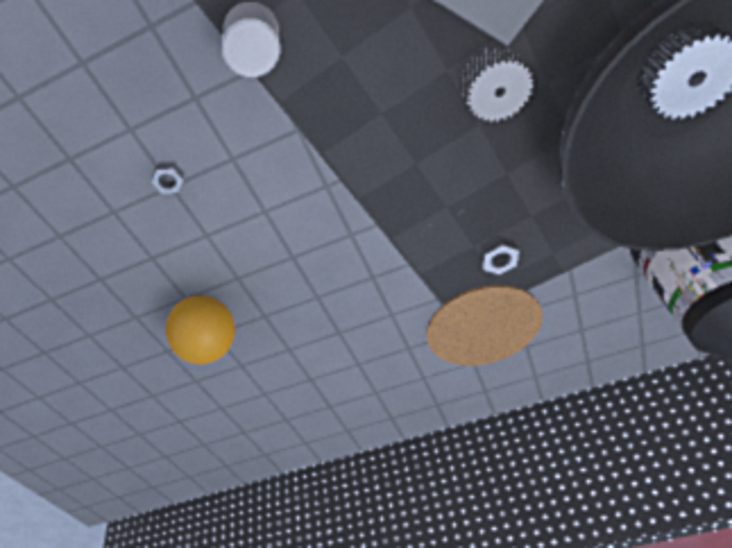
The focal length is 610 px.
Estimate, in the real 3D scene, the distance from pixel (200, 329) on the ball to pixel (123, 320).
9.5 centimeters
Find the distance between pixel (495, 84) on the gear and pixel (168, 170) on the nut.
21.6 centimeters
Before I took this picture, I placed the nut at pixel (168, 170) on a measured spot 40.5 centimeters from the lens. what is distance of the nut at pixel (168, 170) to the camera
40.5 centimeters
